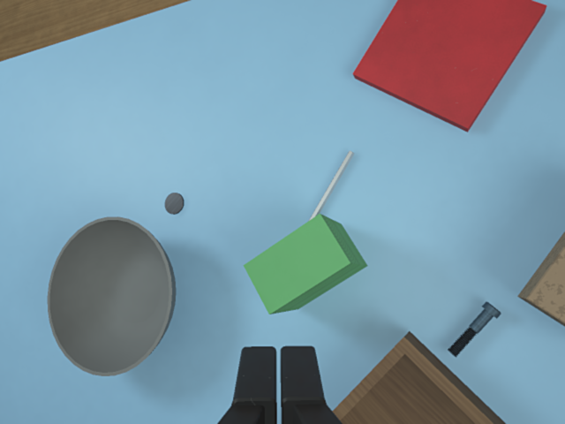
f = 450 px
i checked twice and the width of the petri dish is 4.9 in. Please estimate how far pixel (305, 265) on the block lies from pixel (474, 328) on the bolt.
Approx. 5 in
